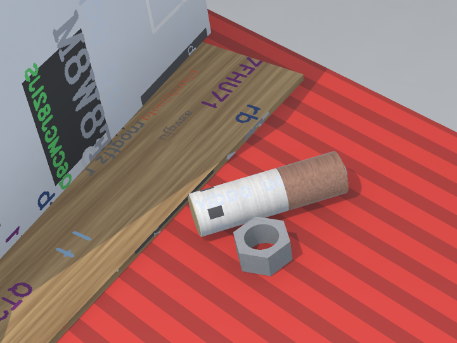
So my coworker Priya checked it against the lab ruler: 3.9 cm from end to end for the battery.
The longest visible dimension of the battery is 3.9 cm.
